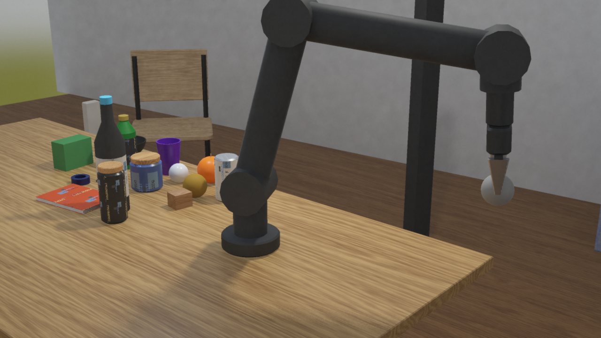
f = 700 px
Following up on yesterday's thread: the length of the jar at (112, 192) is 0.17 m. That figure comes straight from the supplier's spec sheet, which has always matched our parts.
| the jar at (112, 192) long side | 0.17 m. |
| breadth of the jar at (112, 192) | 0.07 m. |
